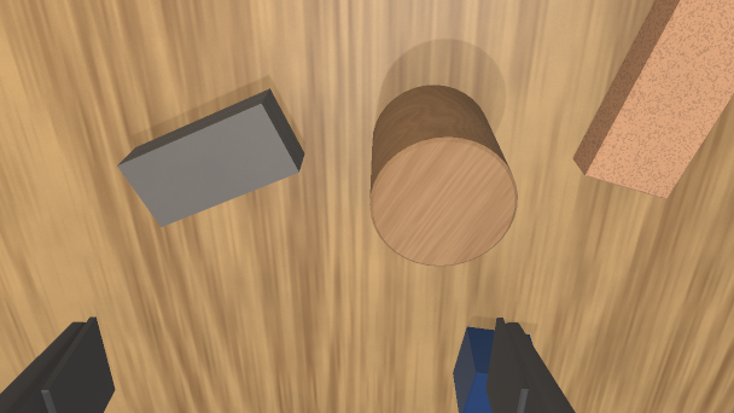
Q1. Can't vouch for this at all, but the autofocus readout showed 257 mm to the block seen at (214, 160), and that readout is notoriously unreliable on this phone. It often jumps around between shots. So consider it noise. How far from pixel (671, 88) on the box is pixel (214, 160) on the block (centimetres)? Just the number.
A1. 19.5

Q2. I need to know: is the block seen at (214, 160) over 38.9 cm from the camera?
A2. no

